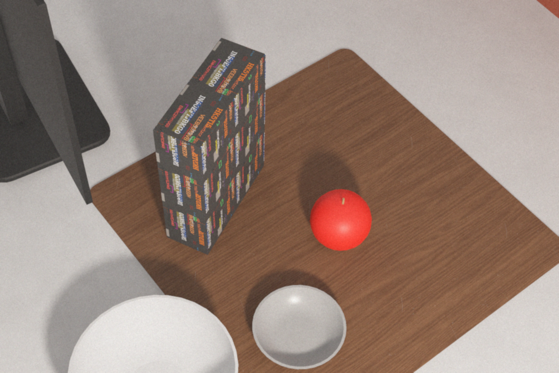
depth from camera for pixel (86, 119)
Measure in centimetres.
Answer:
around 127.4 cm
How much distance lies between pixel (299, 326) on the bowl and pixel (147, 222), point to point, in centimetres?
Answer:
around 23.9 cm
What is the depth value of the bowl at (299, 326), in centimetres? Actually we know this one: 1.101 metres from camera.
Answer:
110.1 cm
